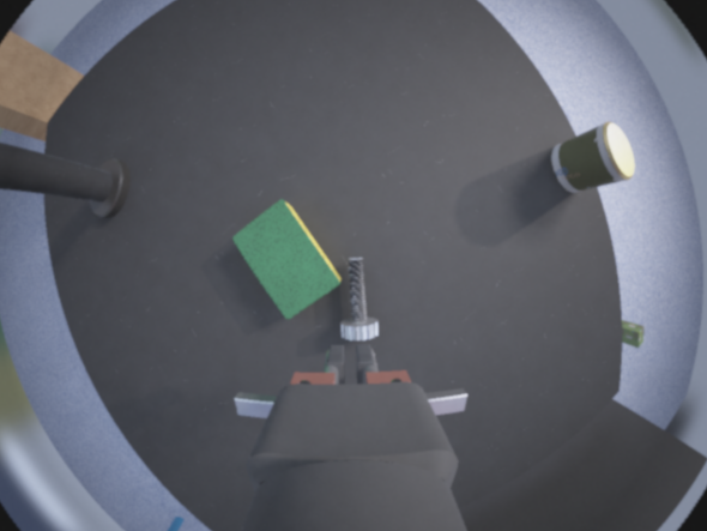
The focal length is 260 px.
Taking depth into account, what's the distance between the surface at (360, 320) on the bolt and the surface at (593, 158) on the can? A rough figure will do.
Roughly 34 centimeters.
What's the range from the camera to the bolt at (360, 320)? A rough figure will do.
Roughly 25 centimeters.
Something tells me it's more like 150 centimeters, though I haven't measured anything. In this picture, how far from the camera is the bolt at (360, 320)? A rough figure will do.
Roughly 25 centimeters.
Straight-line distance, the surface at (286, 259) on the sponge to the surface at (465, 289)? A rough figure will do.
Roughly 20 centimeters.
